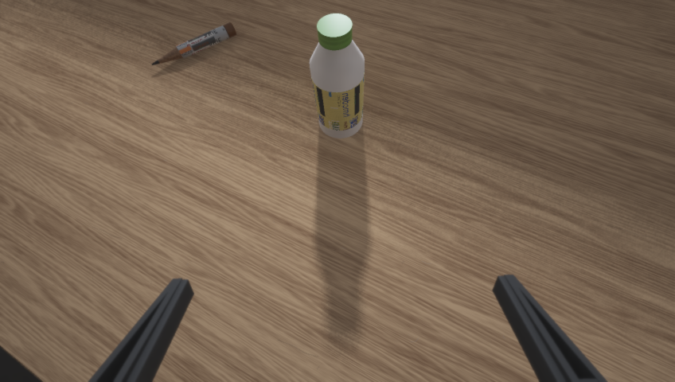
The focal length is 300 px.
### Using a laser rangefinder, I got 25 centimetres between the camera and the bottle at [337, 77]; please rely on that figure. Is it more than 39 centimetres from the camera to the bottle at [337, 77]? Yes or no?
No

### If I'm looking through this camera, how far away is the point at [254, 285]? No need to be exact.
~26 centimetres

